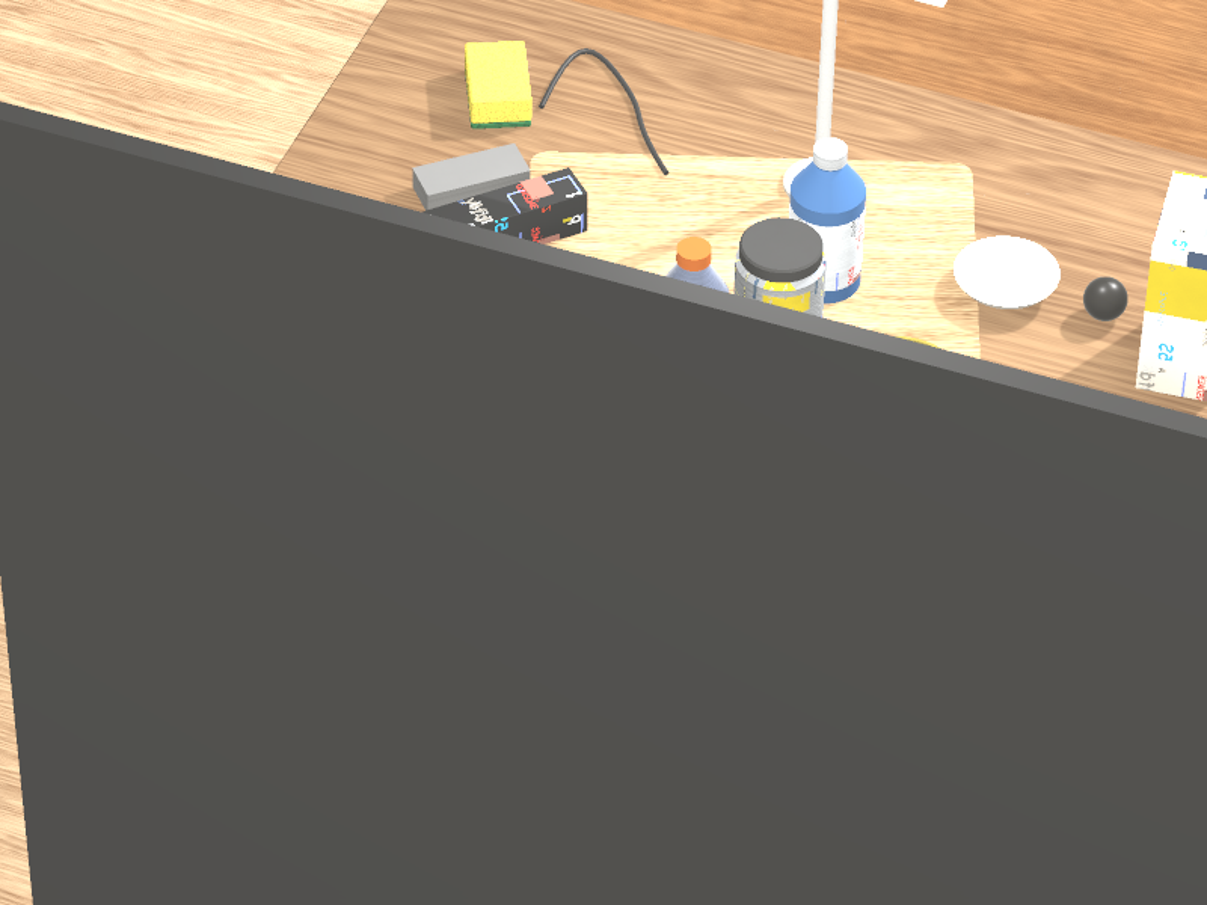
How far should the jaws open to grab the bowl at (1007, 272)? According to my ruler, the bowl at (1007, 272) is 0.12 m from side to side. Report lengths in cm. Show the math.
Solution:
True size = 12.0 cm (given)
There's nothing to calculate: the width is 12.0 cm.
